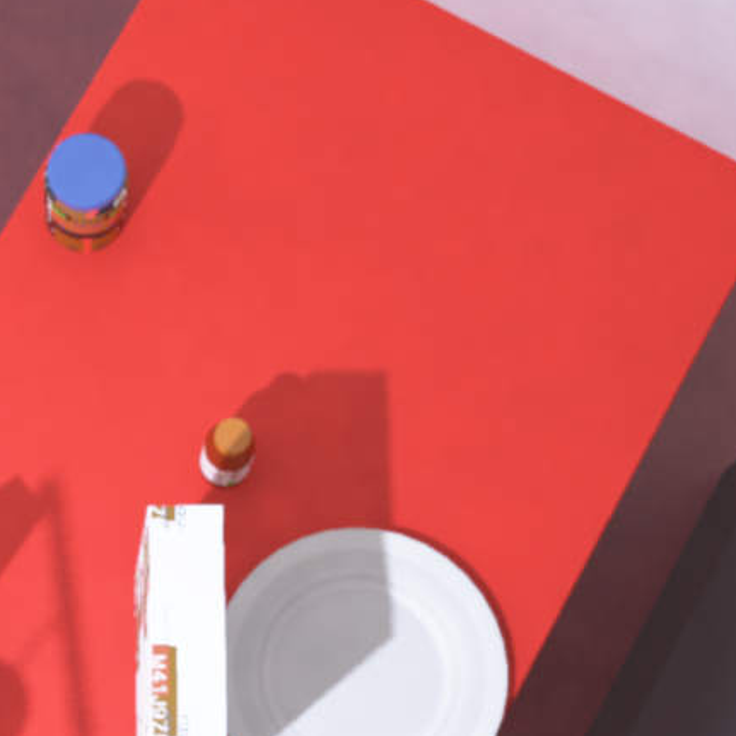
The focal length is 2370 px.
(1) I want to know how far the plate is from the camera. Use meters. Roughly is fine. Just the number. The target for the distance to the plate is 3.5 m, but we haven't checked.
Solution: 2
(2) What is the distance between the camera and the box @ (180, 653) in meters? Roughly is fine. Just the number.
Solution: 1.8
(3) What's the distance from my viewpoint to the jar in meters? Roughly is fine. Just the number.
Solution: 2
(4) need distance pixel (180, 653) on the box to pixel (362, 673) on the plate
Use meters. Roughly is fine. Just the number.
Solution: 0.3
